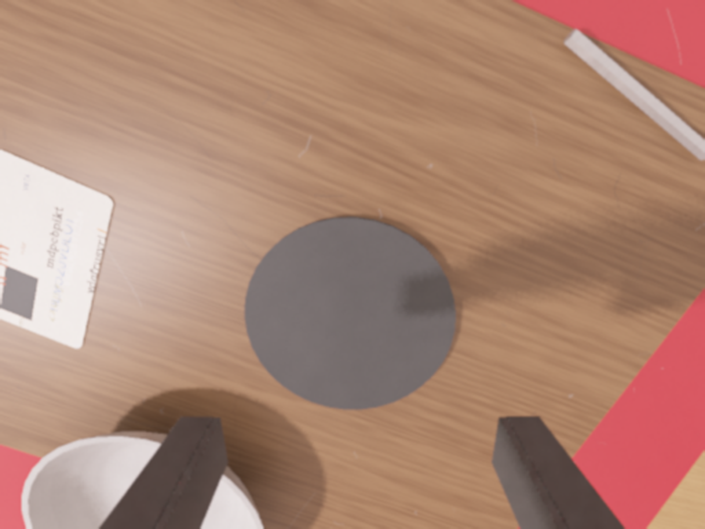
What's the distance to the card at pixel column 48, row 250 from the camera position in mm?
163 mm.
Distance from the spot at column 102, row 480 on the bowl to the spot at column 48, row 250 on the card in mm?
138 mm.
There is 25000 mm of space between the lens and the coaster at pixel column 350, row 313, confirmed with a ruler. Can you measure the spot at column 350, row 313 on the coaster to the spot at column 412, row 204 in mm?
58 mm.
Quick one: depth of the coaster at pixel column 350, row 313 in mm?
I think there's been a mix-up: it looks like 162 mm, not 25000 mm.
